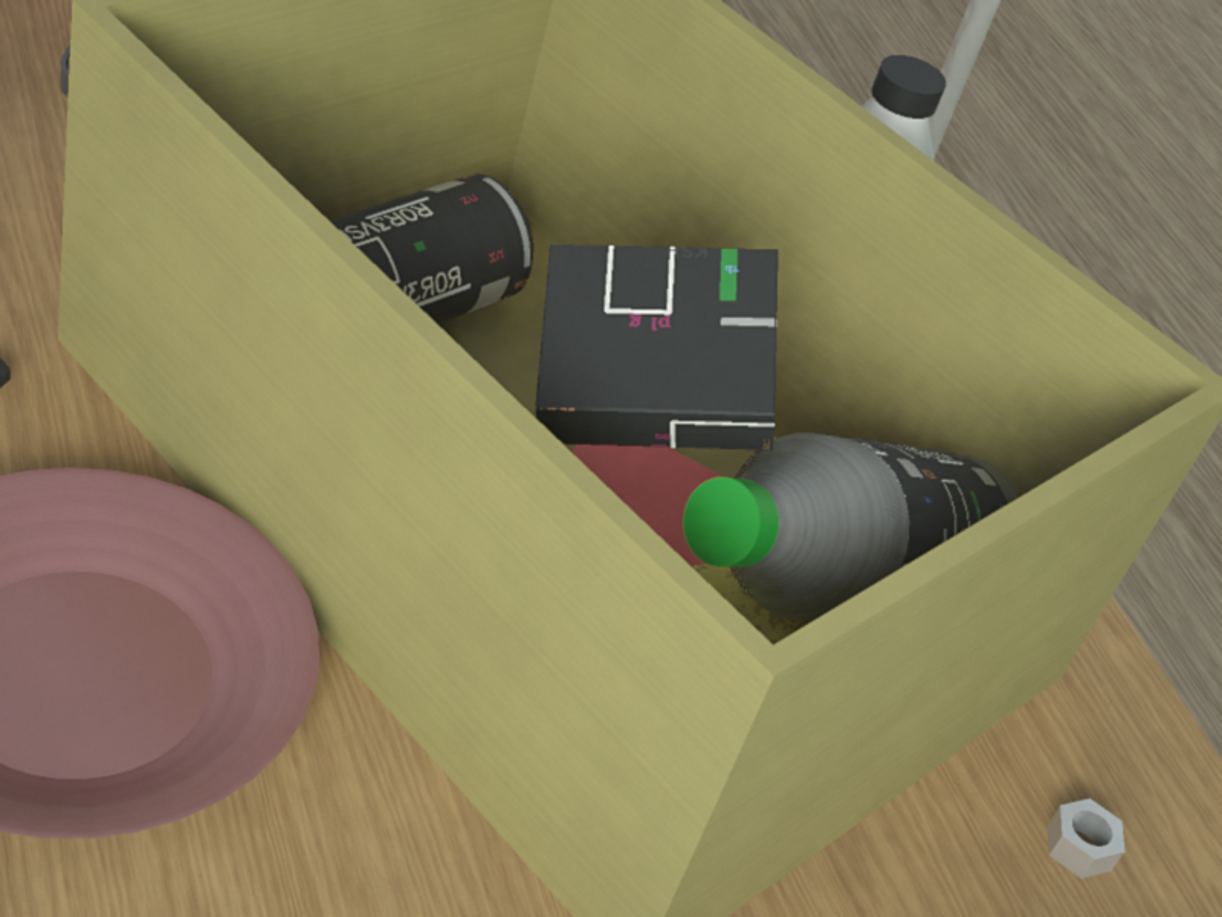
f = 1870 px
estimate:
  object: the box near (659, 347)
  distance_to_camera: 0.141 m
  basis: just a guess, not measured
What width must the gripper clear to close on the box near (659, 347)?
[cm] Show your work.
Distance from the camera ≈ 66.0 cm
Opposite edges: (541, 343), (775, 350)
Size in the image = √((775 − 541)² + (350 − 343)²) = 234 px
Physical size = distance from the camera × size in the image ÷ focal length = 66.0 × 234 ÷ 1870 = 8.3 cm
